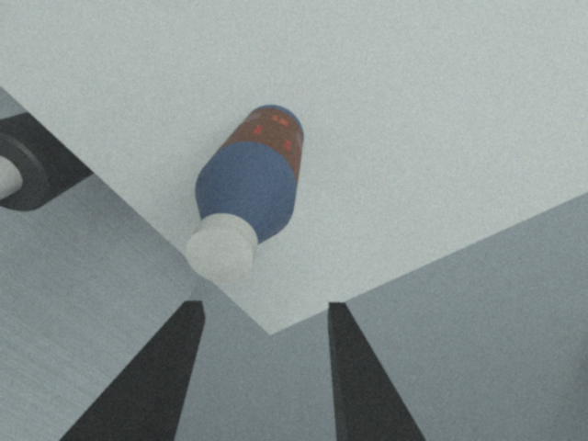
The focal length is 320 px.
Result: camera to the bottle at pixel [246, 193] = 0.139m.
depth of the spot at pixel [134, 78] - 0.245m
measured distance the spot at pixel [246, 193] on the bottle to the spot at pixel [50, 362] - 0.457m
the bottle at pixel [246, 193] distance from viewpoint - 0.139m
